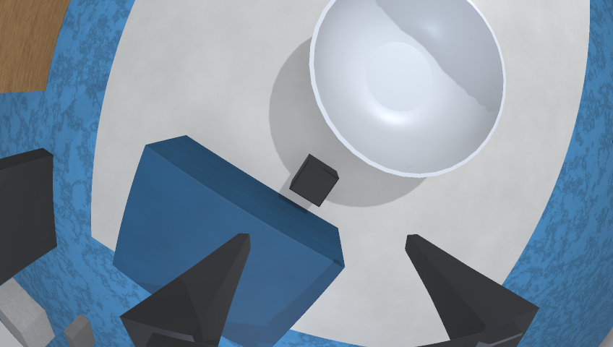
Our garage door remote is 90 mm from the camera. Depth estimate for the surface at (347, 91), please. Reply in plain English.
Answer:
The camera is 206 mm from the surface at (347, 91).
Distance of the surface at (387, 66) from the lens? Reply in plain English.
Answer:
Roughly 206 mm from the viewpoint.
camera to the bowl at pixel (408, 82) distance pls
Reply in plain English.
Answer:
Looks like 209 mm.
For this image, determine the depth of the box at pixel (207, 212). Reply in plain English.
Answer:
I'd estimate 174 mm.
